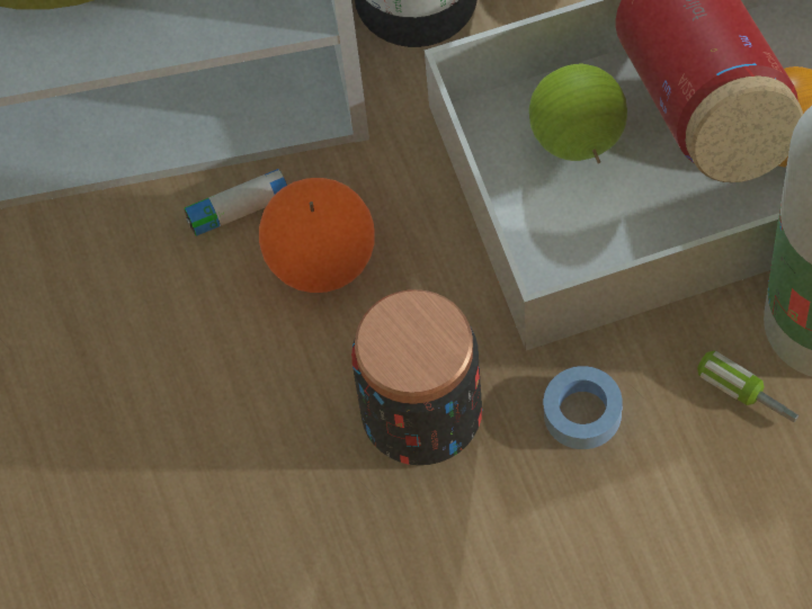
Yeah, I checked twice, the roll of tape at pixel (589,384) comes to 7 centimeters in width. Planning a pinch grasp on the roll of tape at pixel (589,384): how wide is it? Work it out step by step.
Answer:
Real size = 7.0 cm (your figure)
There's nothing to calculate: the width is 7.0 cm.
